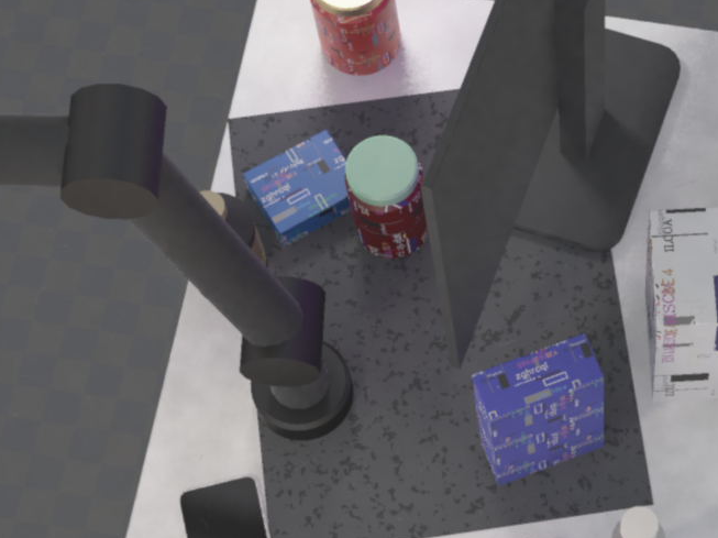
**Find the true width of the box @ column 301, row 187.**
Edge to edge, the box @ column 301, row 187 spans 0.3 feet.

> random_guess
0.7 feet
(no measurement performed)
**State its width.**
Width-wise, the box @ column 301, row 187 comes in at 0.3 feet.

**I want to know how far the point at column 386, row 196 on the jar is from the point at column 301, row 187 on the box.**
Taking depth into account, the point at column 386, row 196 on the jar and the point at column 301, row 187 on the box are 0.5 feet apart.

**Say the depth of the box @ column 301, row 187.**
The z-distance from the camera to the box @ column 301, row 187 is 6.7 feet.

